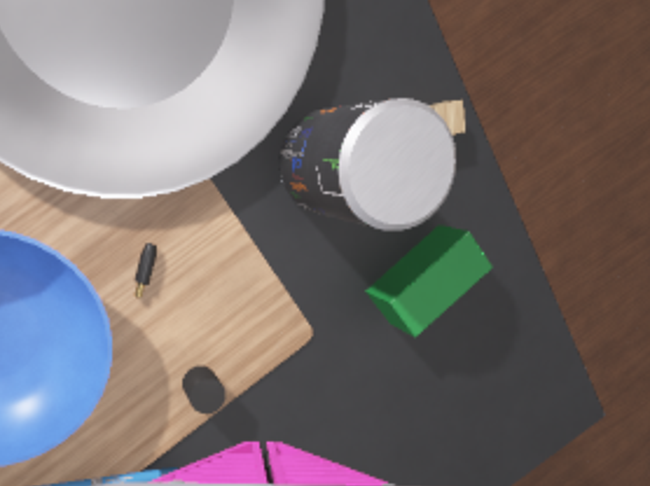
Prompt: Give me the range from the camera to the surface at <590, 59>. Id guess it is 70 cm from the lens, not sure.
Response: I'd say 168.8 cm.

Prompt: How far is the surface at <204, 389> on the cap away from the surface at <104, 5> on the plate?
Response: roughly 25.8 cm

